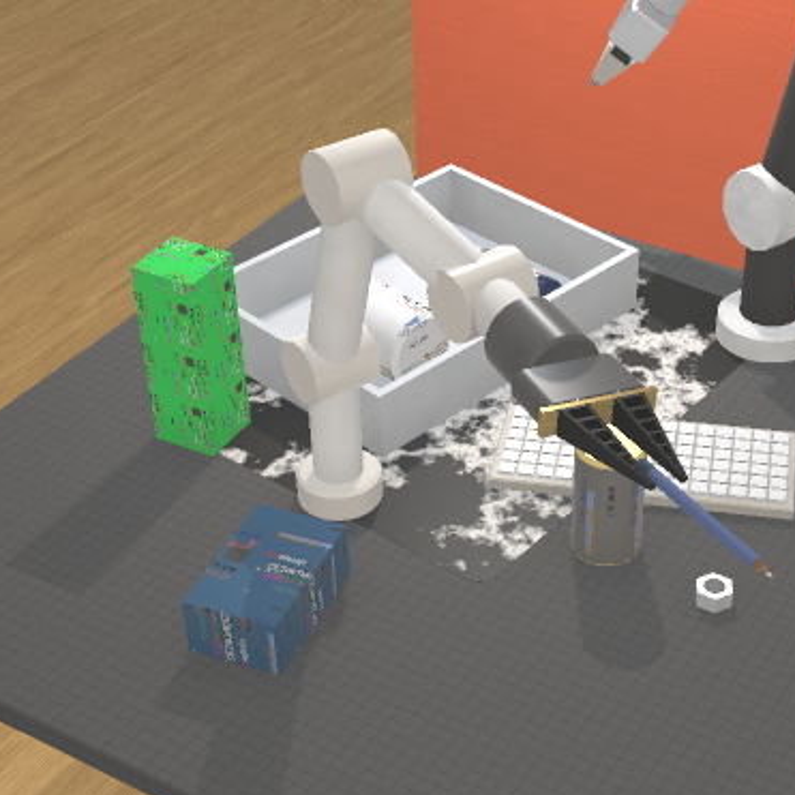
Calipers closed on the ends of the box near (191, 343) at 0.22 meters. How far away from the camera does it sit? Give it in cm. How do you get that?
Physical size = 22.0 cm (given)
Edge pixels: (178, 238), (202, 451)
Apparent size = √((202 − 178)² + (451 − 238)²) = 214 px
Focal length ≈ 1670 px
Depth = focal length × physical size ÷ apparent size = 1670 × 22.0 ÷ 214 = 171.7 cm
